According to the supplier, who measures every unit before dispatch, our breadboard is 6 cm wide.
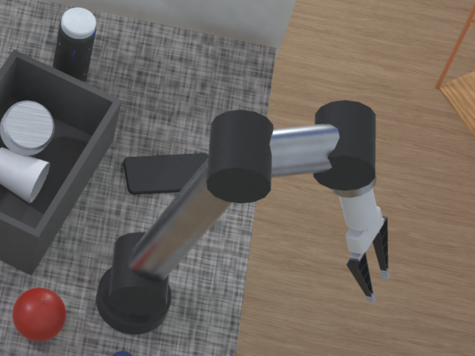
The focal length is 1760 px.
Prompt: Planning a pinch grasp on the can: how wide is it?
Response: About 8 cm.

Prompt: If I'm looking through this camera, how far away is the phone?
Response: About 294 cm.

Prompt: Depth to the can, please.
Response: About 284 cm.

